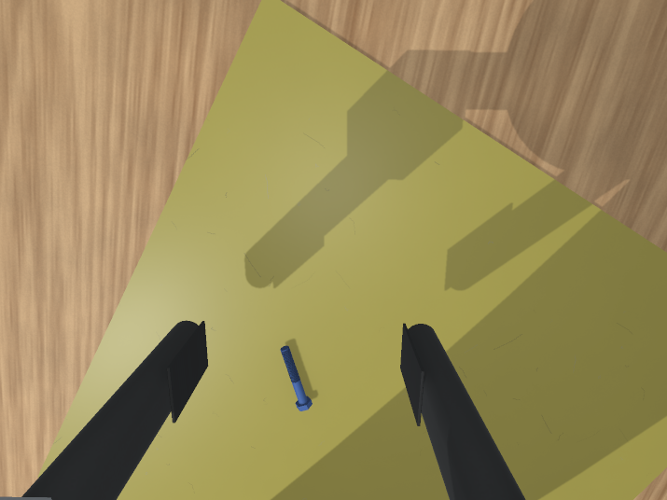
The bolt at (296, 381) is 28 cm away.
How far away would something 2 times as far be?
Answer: 56 cm.
